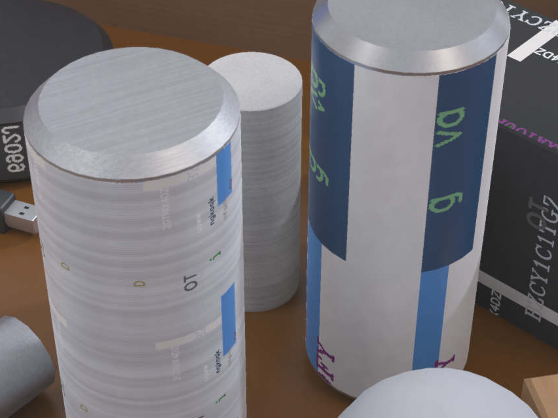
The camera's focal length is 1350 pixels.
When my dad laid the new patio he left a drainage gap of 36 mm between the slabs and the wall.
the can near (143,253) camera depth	325 mm
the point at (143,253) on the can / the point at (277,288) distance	137 mm
